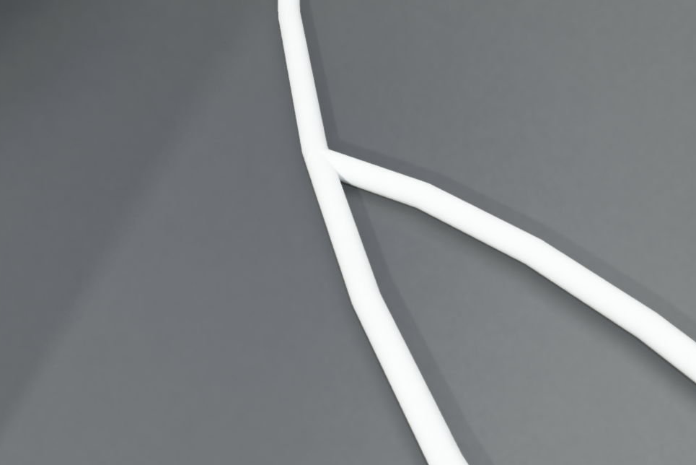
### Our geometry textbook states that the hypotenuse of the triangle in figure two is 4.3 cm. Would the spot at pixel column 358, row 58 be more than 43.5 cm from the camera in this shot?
no

